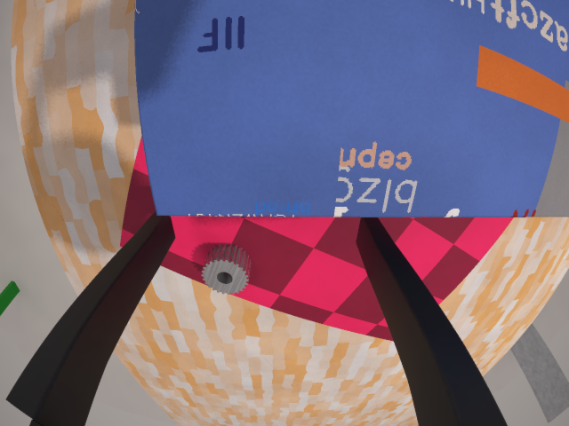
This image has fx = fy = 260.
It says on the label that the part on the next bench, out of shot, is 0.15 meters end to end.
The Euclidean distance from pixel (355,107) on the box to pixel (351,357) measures 0.287 meters.
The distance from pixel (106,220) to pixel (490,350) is 0.535 meters.
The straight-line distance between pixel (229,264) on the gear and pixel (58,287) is 2.247 meters.
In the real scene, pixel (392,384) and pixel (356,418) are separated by 0.165 meters, point to point.
